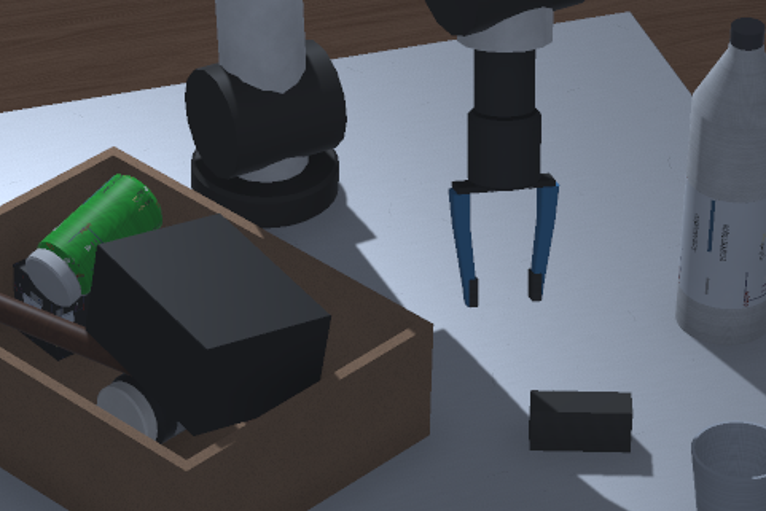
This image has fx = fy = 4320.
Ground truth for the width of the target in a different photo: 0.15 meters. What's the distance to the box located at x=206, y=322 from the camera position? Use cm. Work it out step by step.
True size ≈ 19.7 cm
Endpoints: (124, 239), (285, 400)
Size in the image = √((285 - 124)² + (400 - 239)²) = 228 px
Distance from the camera = focal length · true size / size in the image = 4320 · 19.7 / 228 = 373.3 cm
